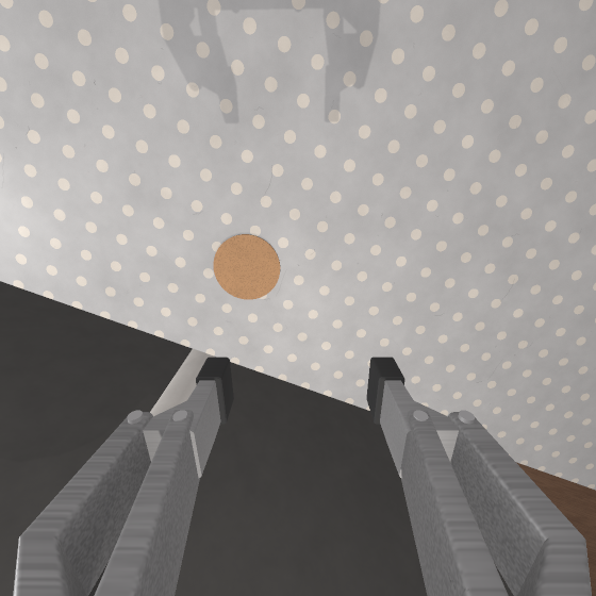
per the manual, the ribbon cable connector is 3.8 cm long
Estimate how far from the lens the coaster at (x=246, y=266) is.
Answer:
About 40.3 cm from the camera.
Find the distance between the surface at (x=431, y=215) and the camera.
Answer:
38.6 cm.
